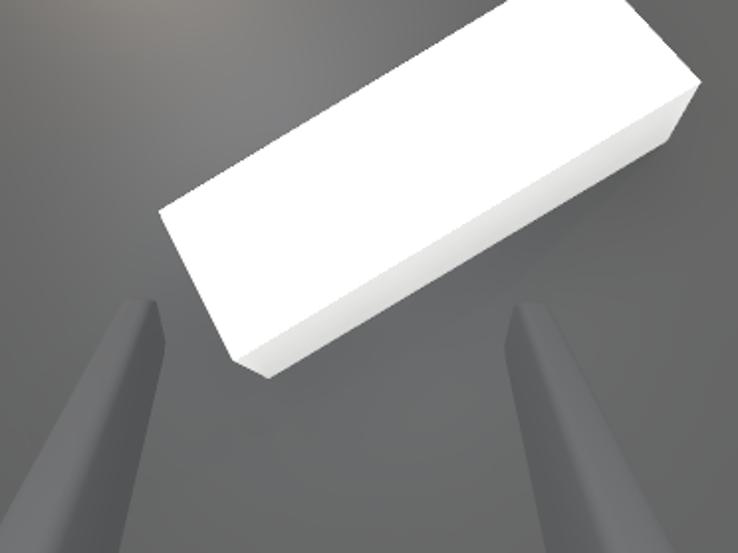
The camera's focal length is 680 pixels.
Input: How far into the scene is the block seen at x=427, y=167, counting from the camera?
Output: The block seen at x=427, y=167 sits about 0.193m away.
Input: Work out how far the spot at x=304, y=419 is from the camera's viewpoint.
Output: I'd estimate 0.215m.
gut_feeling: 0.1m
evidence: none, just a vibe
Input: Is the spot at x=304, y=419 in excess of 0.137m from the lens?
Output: Yes
